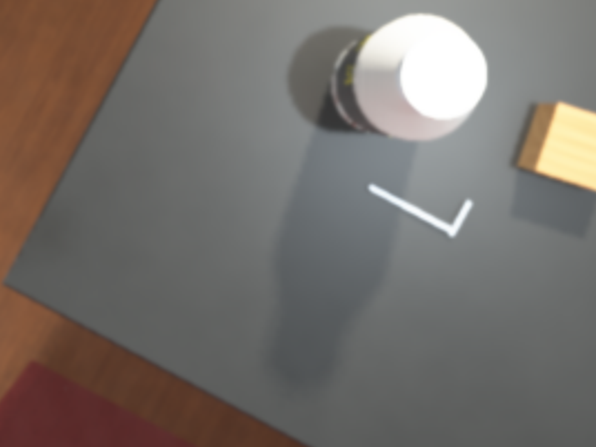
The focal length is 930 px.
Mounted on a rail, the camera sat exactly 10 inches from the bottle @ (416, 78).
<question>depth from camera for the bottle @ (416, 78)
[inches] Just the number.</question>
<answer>10</answer>
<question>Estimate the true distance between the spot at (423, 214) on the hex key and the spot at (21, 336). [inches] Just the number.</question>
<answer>28</answer>
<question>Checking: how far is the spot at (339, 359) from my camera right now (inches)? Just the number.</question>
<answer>15</answer>
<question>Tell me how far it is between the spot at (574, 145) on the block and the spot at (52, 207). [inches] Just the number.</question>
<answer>8</answer>
